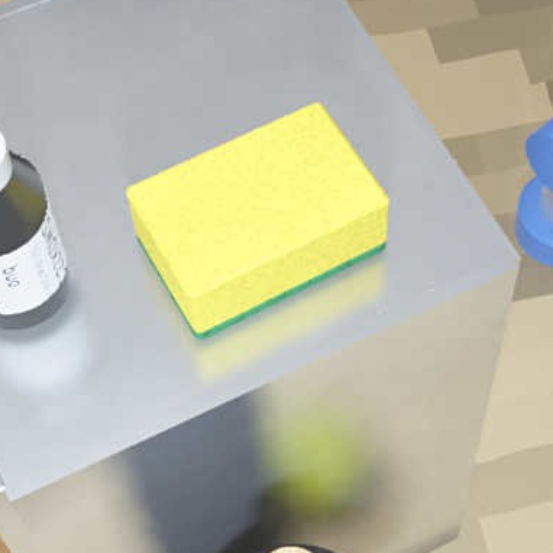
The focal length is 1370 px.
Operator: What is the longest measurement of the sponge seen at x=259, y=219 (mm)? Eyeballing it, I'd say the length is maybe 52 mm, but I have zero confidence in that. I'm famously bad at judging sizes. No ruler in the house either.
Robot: Maybe 102 mm.
